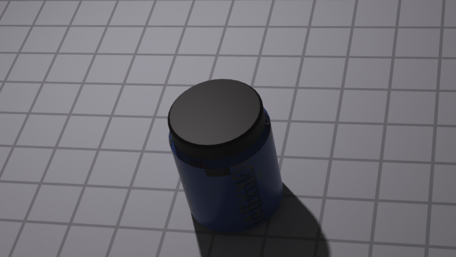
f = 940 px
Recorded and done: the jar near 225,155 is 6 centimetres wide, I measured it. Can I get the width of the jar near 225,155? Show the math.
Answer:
Real span = 6.0 cm, as given
Answer: 6.0 cm
